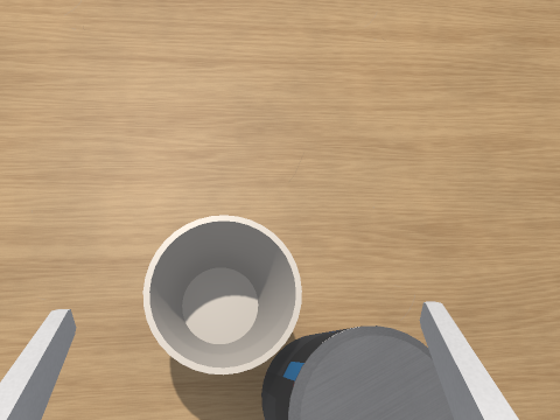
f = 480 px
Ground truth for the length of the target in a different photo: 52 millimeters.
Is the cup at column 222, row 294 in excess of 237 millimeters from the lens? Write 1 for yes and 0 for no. 1
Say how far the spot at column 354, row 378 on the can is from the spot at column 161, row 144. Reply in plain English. From the spot at column 354, row 378 on the can to the spot at column 161, row 144 it is 208 millimeters.
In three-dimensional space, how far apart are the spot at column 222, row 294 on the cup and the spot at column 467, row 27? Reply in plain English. The distance from the spot at column 222, row 294 on the cup to the spot at column 467, row 27 is 294 millimeters.
